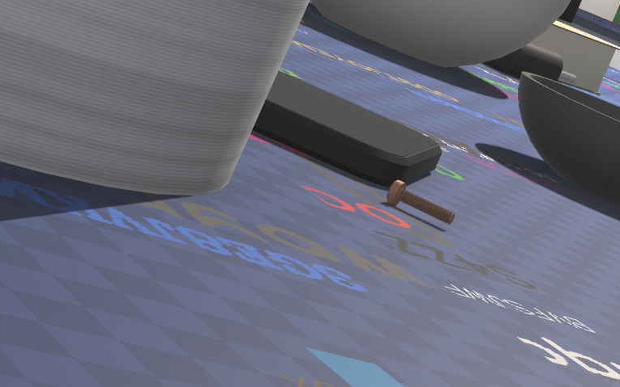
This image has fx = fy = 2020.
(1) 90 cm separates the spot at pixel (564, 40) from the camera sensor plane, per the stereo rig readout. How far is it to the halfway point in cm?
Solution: Going by the figure you gave, it's 45 cm.
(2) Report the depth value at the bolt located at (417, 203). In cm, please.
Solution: 34.6 cm.
